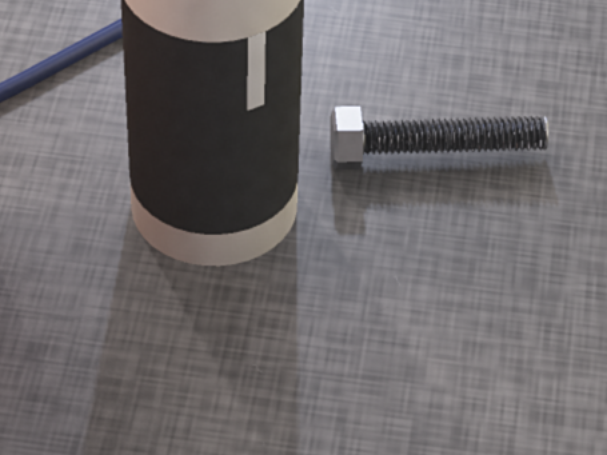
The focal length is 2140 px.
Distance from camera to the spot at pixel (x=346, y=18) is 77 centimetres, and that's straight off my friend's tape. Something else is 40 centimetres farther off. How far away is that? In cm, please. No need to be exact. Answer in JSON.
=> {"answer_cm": 117}
